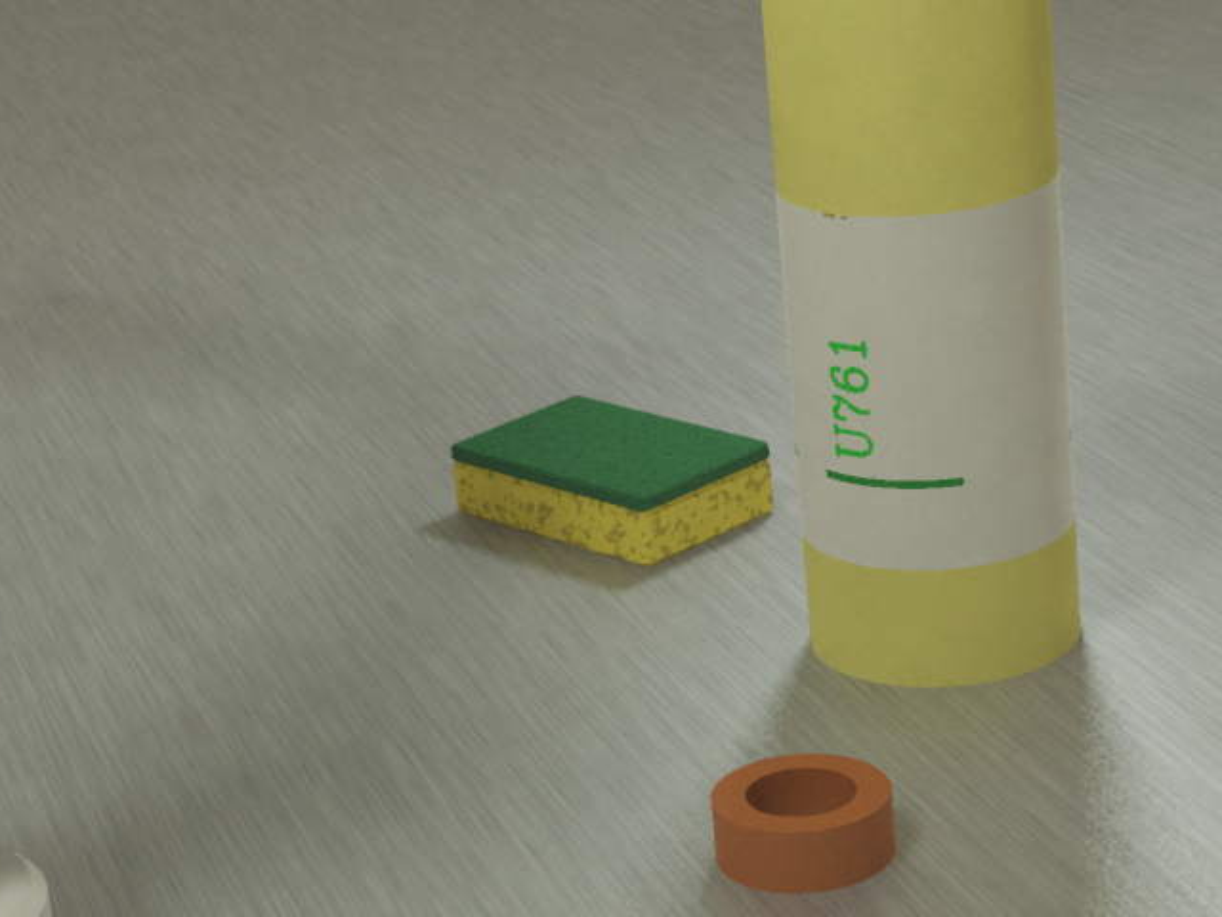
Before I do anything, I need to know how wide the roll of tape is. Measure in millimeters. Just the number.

50

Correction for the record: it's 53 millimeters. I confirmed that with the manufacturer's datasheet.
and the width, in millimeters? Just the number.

53

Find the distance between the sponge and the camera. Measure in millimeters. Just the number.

1275

